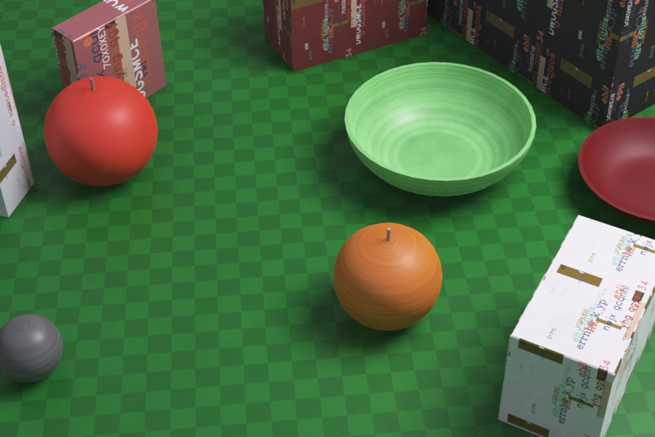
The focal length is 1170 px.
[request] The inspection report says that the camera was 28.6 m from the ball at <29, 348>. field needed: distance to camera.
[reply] That 28.6 m doesn't fit this picture. I'd estimate 28.6 in.
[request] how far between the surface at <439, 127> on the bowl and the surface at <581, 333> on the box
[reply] 11.8 in.
